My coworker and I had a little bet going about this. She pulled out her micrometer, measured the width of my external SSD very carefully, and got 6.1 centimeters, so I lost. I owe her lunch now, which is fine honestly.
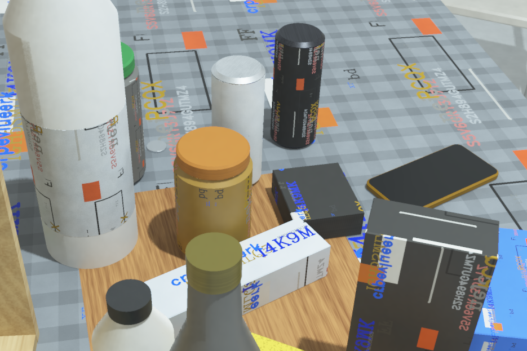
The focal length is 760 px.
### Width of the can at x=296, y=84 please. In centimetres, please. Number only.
5.1

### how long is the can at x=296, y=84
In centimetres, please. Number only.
14

